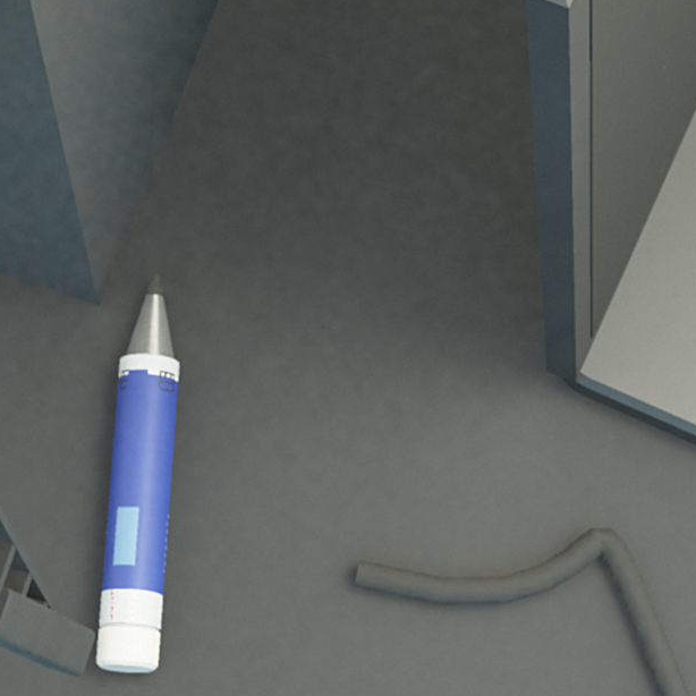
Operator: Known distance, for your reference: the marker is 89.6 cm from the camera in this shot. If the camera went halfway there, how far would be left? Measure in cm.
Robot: Going by the figure you gave, it's 44.8 cm.
